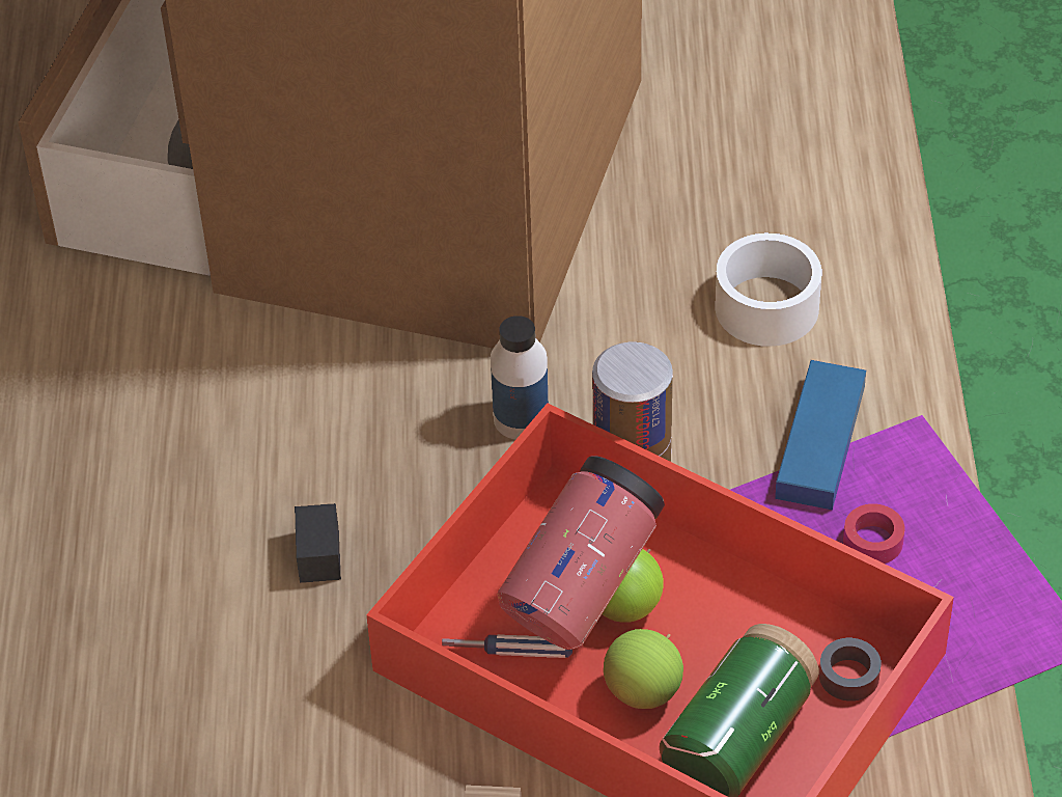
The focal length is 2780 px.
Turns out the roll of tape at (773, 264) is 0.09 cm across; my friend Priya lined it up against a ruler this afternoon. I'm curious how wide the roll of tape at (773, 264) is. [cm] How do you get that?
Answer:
0.09 cm can't be right, so I'll go by the picture.
Distance from the camera ≈ 243.8 cm
Endpoints: (715, 288), (819, 291)
Size in pixels = √((819 - 715)² + (291 - 288)²) = 104 px
True size = distance from the camera · size in pixels / focal length = 243.8 · 104 / 2780 = 9.1 cm
